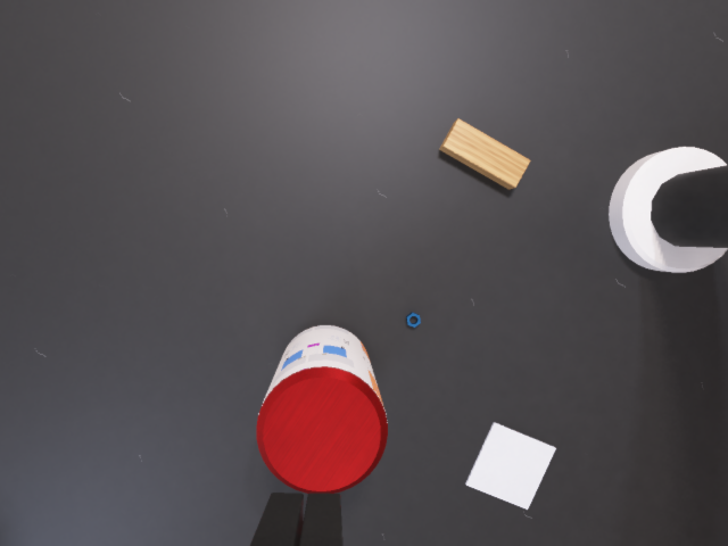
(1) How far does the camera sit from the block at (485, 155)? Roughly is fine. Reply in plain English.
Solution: Estimated at 34cm.
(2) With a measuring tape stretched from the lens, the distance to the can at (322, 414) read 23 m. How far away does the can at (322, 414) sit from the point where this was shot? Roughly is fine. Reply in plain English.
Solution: About 23cm, going by the photo. Is 23 m a typo?
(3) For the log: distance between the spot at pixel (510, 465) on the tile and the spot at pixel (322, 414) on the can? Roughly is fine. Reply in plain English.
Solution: 21cm or so.
